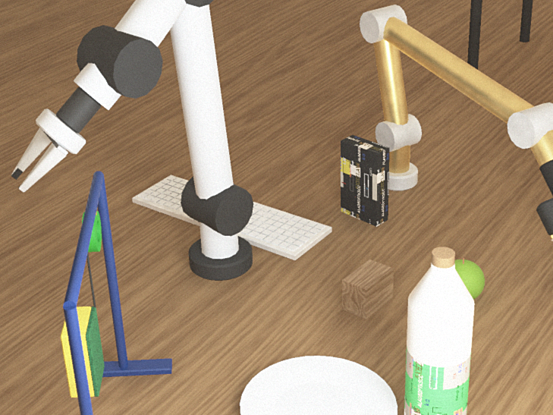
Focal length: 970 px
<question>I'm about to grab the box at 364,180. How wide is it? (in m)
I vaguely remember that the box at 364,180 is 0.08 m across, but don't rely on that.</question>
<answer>0.1 m, roughly.</answer>
